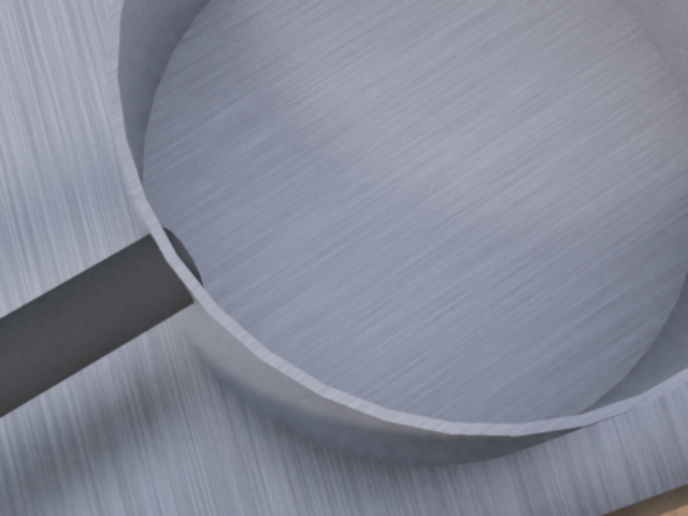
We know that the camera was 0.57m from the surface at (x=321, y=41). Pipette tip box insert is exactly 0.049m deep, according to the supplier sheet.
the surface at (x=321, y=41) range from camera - 0.57m
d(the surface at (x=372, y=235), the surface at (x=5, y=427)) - 0.14m
